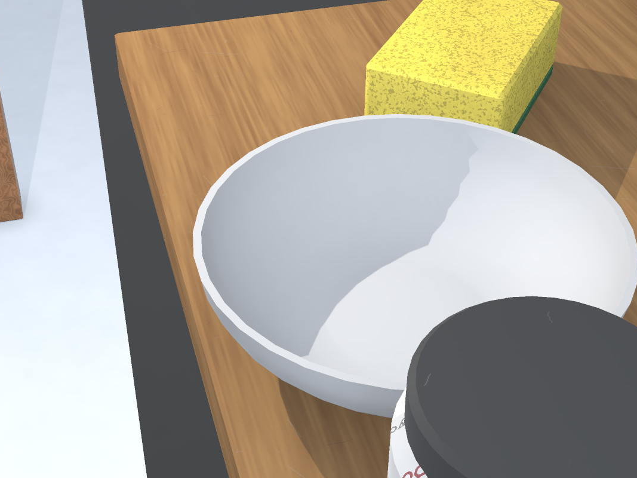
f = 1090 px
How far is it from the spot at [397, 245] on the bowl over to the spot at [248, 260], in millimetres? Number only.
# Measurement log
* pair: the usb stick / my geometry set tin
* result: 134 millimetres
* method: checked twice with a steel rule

67

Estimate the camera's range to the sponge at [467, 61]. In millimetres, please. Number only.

501

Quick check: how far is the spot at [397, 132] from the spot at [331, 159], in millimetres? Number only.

30

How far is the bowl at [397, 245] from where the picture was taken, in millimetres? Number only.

452

